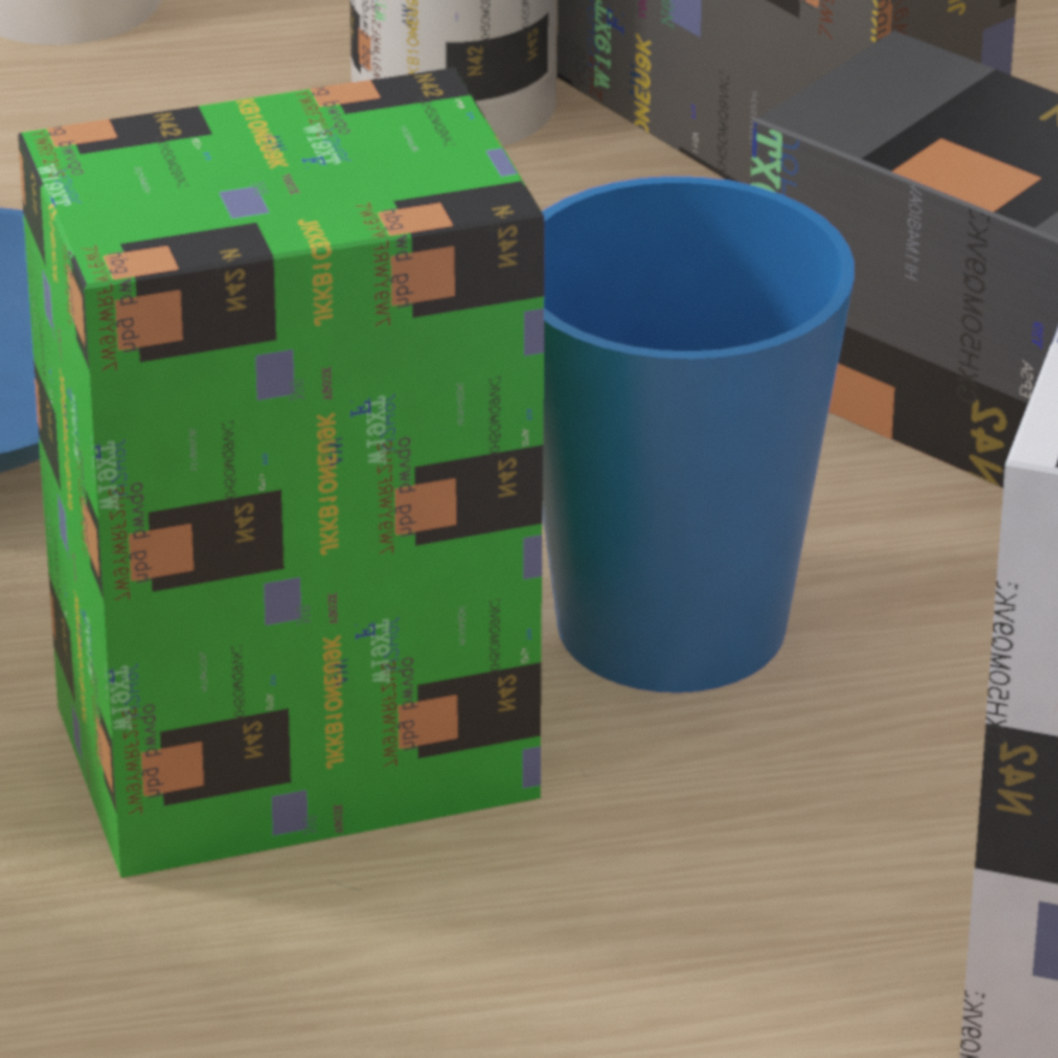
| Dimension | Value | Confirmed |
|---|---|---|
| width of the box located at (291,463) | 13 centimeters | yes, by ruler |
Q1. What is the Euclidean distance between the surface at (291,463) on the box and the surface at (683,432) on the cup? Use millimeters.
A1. approximately 115 mm

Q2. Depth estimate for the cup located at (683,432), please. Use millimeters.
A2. approximately 1153 mm

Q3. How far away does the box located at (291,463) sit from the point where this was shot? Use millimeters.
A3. approximately 1094 mm

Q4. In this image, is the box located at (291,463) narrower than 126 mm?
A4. no

